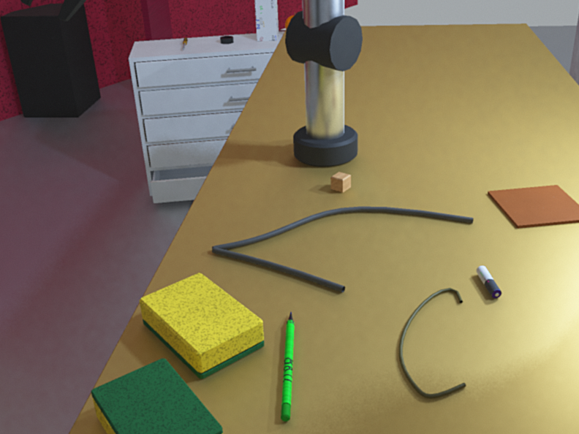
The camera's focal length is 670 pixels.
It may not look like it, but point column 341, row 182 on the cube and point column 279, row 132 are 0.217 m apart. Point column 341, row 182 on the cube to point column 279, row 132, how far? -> 0.217 m
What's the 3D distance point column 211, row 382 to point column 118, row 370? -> around 0.077 m
